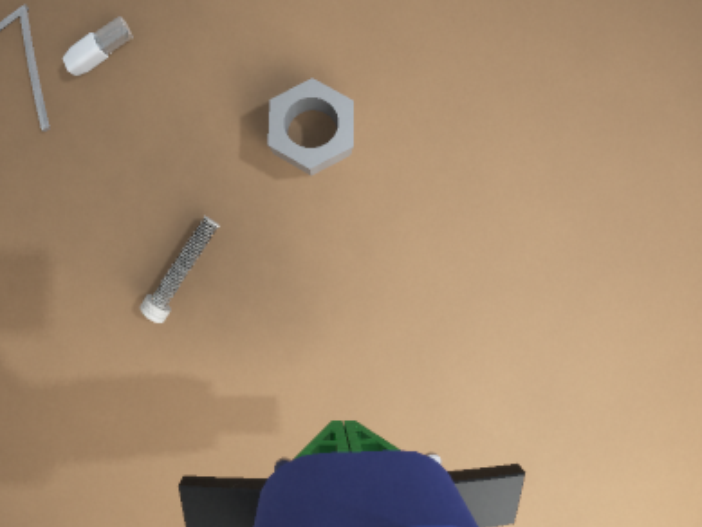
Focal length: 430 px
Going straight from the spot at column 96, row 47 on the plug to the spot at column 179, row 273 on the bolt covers 113 millimeters.
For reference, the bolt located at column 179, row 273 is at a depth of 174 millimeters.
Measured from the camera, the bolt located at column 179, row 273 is 174 millimeters away.
